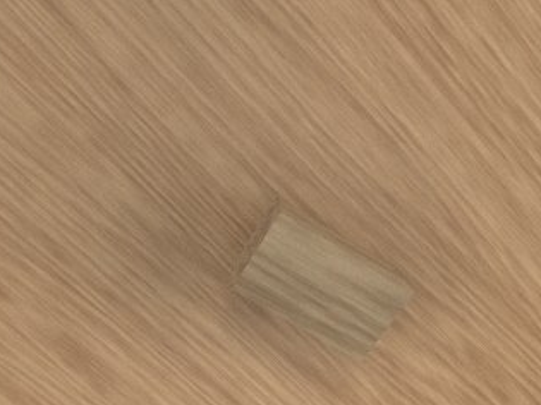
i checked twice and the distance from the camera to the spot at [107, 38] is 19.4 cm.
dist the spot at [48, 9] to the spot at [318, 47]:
10.1 cm
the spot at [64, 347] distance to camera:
21.5 cm
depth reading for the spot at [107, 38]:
19.4 cm
